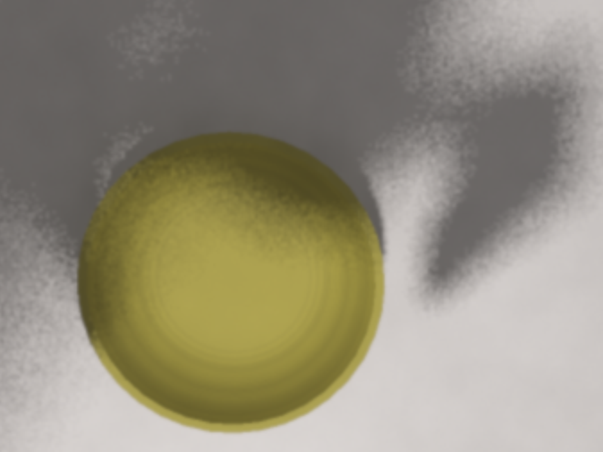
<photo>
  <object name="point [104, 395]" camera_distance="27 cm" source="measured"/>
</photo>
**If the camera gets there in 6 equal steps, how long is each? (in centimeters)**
4.5 cm

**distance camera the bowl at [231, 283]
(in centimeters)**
26.3 cm

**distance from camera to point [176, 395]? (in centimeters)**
25.5 cm

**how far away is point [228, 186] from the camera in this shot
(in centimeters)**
25.8 cm

